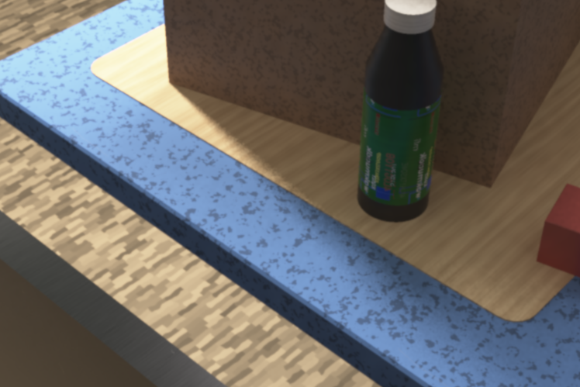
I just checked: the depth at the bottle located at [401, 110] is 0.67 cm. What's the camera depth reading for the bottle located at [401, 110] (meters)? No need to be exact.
0.67 cm can't be right. It looks like about 0.67 meters.
